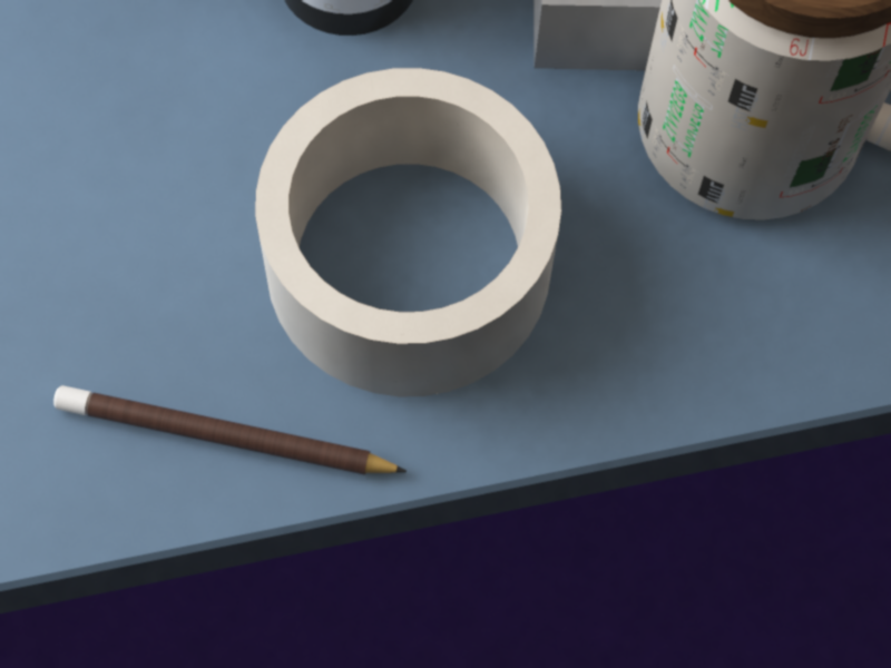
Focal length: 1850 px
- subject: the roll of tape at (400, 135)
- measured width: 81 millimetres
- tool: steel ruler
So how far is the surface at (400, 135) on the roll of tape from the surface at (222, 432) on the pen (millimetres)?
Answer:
approximately 101 millimetres
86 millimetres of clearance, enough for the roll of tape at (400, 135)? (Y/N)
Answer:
Y
